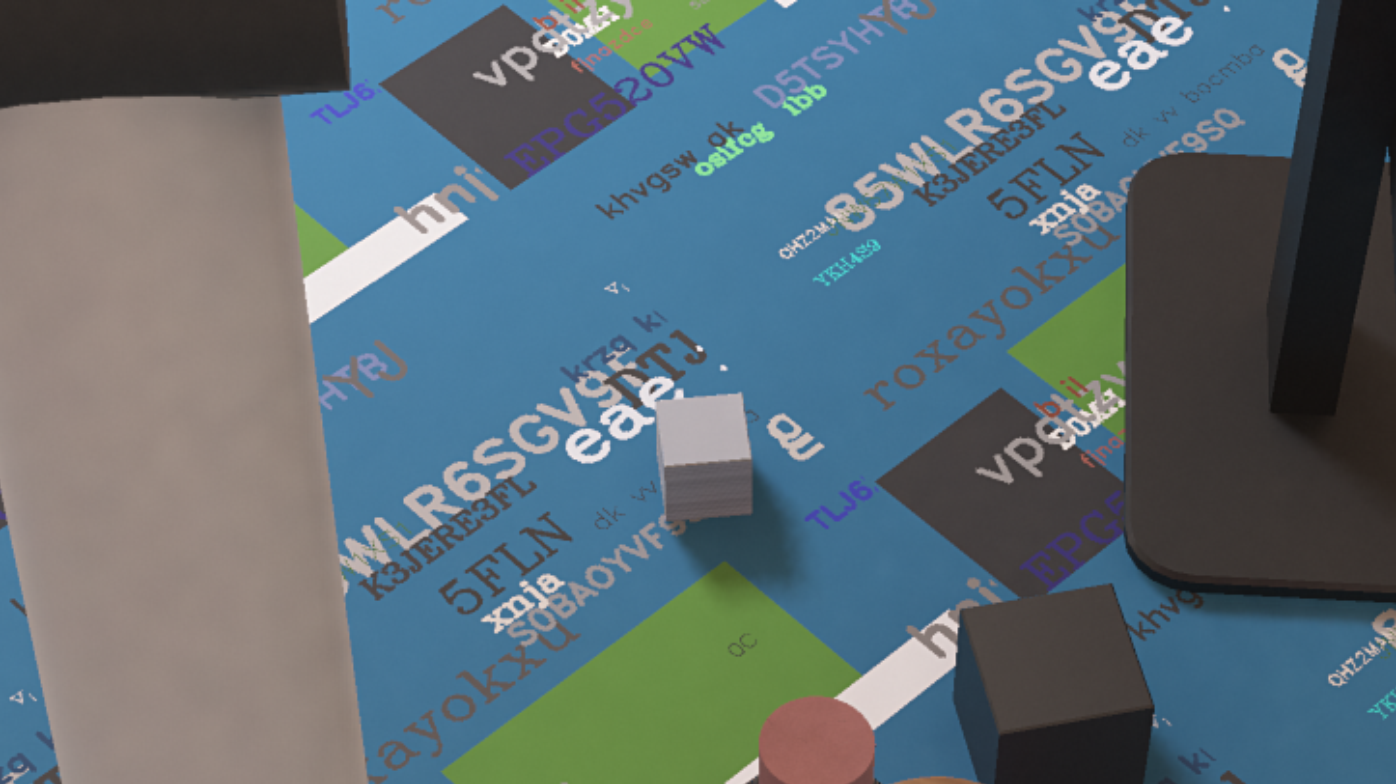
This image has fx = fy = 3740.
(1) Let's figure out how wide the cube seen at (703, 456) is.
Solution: 0.03 m or so.
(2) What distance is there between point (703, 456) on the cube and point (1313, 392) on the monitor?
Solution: It comes to 0.23 m.
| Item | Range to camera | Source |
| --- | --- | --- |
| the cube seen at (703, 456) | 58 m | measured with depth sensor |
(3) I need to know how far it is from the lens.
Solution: Roughly 1.38 m. The 58 m figure must have the wrong number or unit.
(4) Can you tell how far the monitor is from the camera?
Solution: About 1.42 m from the camera.
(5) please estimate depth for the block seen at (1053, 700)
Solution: Around 1.29 m.
